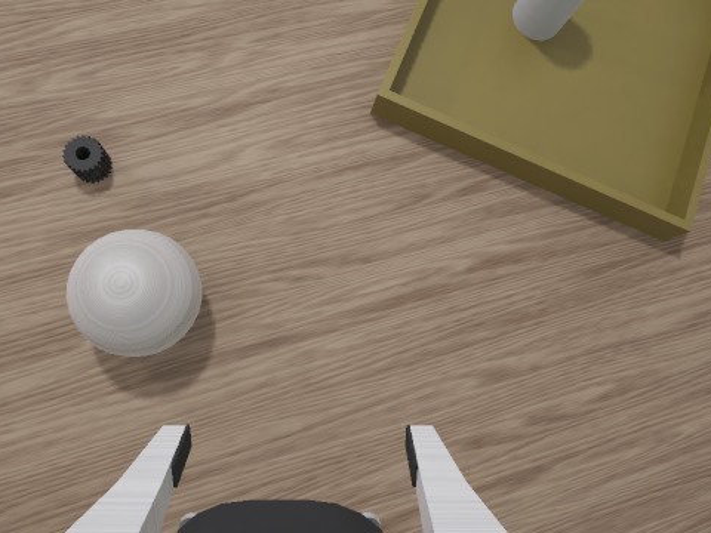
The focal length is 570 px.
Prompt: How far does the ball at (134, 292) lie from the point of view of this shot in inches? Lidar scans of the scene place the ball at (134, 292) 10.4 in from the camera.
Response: The camera is 10.4 in from the ball at (134, 292).

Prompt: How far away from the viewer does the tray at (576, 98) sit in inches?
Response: Depth: 15.4 in.

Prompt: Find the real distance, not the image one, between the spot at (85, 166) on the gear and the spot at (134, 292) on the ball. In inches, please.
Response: Straight line: 3.9 in.

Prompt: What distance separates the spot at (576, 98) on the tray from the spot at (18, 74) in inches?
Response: Straight line: 14.1 in.

